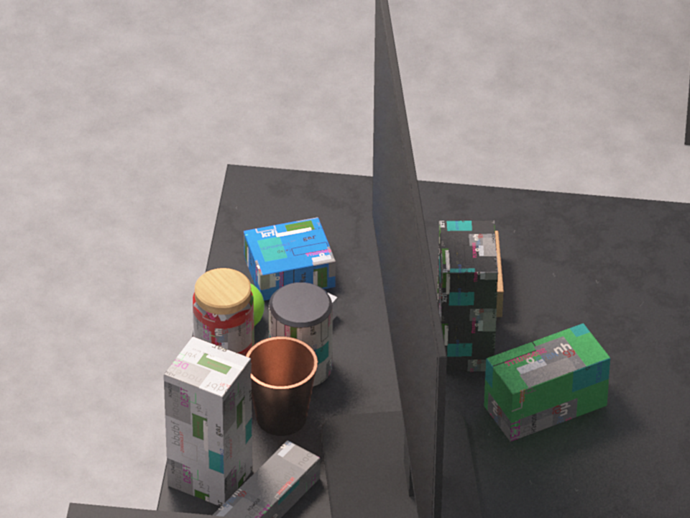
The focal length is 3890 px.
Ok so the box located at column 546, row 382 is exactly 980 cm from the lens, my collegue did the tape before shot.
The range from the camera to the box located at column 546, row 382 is 980 cm.
